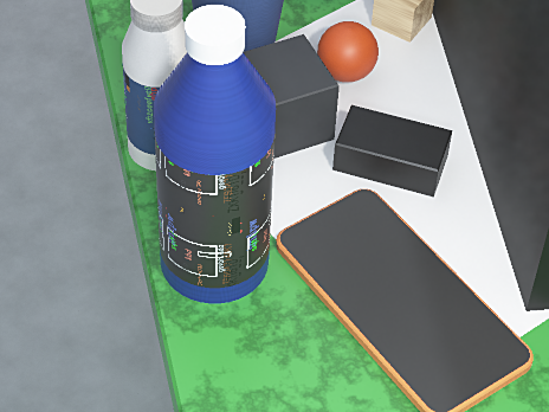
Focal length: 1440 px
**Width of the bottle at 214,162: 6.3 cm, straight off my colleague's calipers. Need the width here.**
6.3 cm

